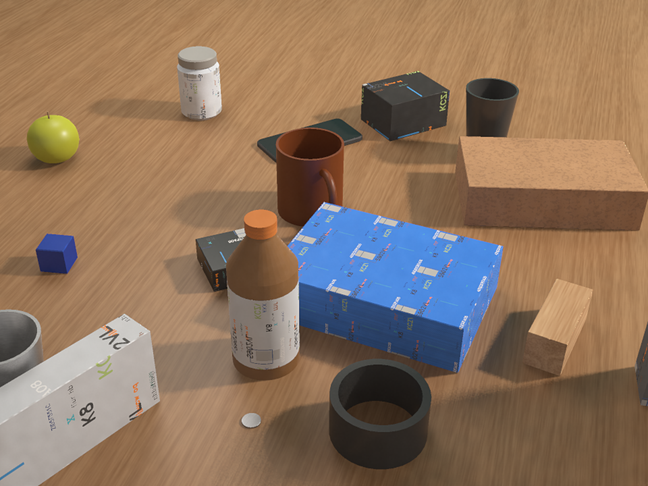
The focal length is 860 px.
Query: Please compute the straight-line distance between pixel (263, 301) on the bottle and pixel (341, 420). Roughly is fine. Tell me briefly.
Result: Around 5 inches.
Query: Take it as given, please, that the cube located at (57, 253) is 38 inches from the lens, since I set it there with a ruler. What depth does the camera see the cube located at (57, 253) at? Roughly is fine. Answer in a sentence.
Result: The depth is 38 inches.
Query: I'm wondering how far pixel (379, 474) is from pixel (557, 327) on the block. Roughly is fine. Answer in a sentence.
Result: I get 9 inches.
